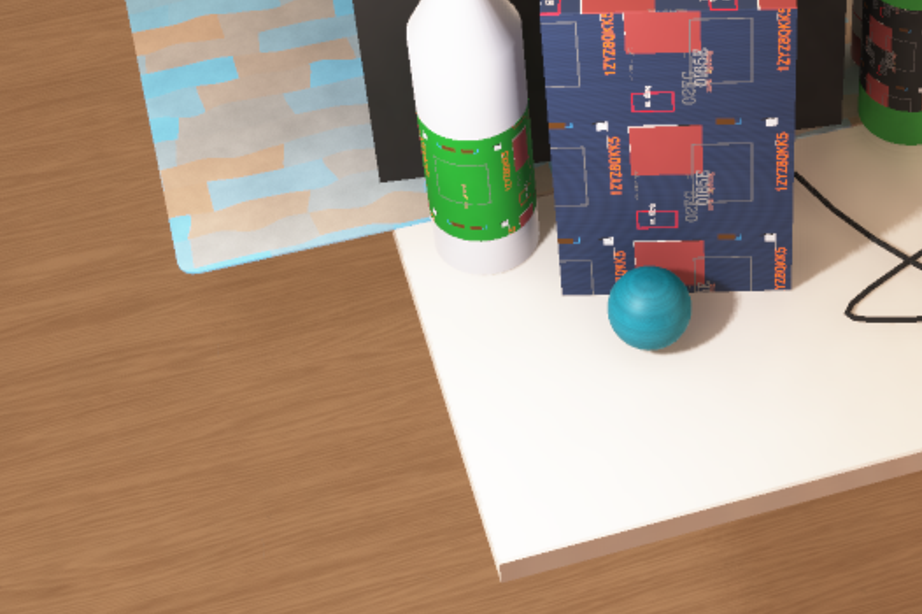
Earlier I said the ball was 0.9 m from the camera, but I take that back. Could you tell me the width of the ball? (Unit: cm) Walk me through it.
Depth ≈ 188.2 cm
Edges: (620, 278), (680, 338)
Apparent size = sqrt((680 - 620)^2 + (338 - 278)^2) = 85 px
Focal length ≈ 2410 px
Real size = depth * apparent size / focal length = 188.2 * 85 / 2410 = 6.6 cm
